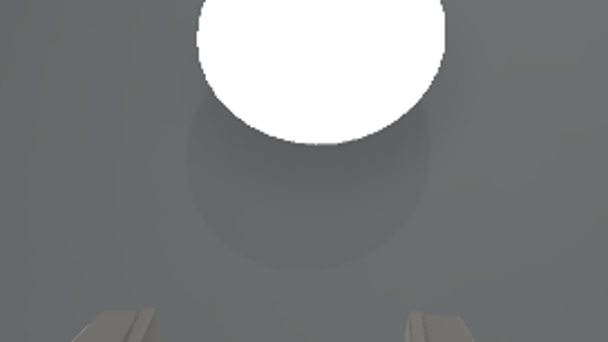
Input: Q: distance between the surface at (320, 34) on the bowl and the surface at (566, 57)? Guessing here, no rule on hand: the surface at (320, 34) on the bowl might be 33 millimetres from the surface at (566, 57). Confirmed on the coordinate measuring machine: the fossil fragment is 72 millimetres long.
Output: My estimate is 151 millimetres.
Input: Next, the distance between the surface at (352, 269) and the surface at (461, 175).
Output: Around 81 millimetres.
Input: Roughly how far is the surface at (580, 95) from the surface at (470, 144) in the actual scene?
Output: Close to 74 millimetres.
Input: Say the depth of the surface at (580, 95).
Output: Close to 345 millimetres.
